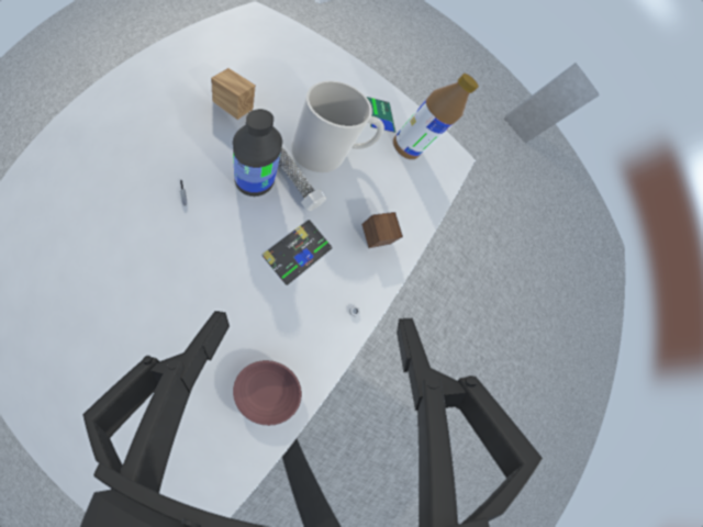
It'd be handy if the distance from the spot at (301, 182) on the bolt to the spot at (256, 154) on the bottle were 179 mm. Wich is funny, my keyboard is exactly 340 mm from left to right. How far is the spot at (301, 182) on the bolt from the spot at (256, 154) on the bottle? 100 mm
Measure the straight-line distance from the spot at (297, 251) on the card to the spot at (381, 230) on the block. 120 mm
